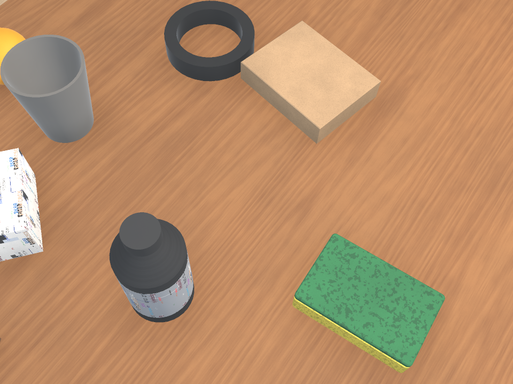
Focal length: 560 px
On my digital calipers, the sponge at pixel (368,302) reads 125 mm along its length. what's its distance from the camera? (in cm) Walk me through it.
True span: about 12.5 cm (your figure)
Edge pixels: (312, 266), (426, 336)
Apparent span = sqrt((426 - 312)^2 + (336 - 266)^2) = 134 px
Distance = focal length * true span / apparent span = 560 * 12.5 / 134 = 52.2 cm
